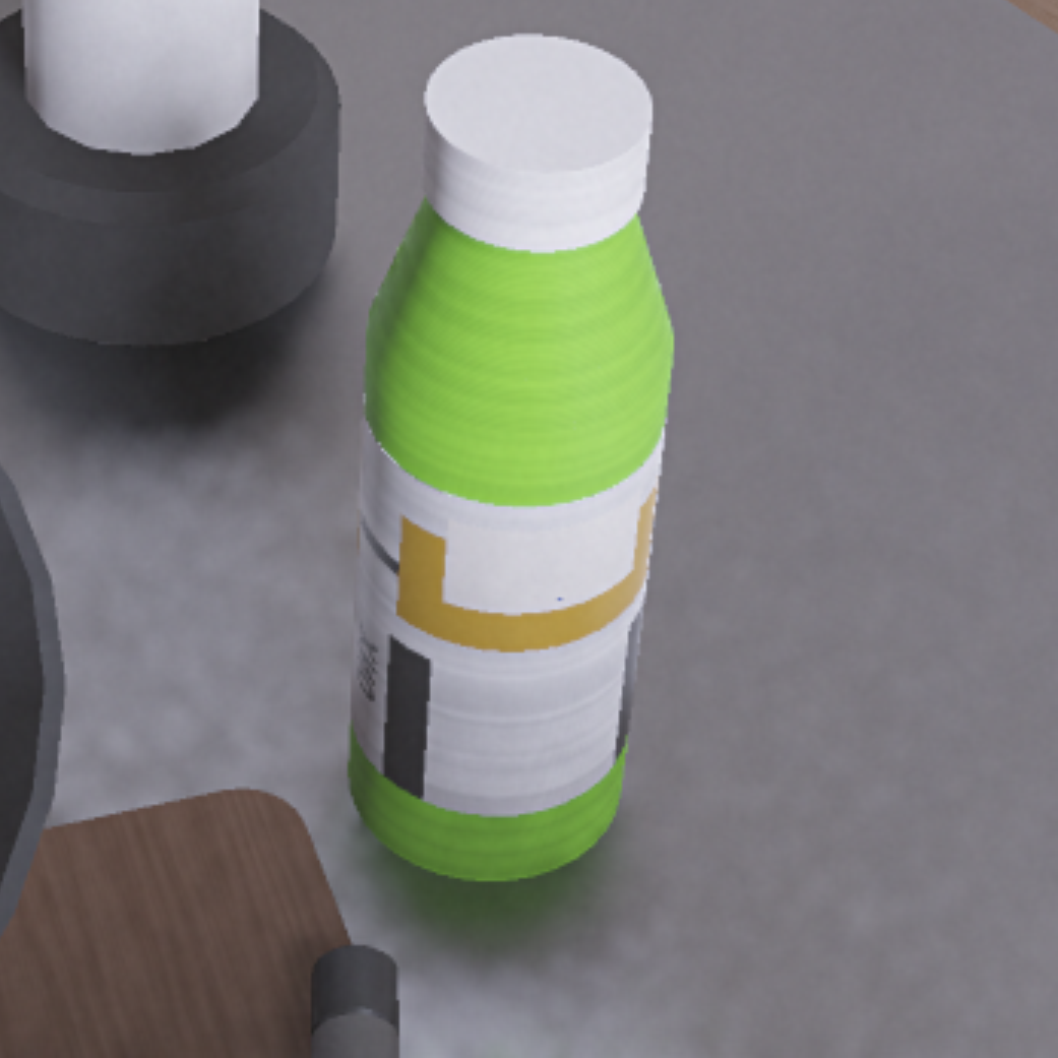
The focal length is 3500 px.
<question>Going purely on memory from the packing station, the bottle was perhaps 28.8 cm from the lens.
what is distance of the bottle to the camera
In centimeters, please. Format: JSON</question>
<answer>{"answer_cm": 47.4}</answer>
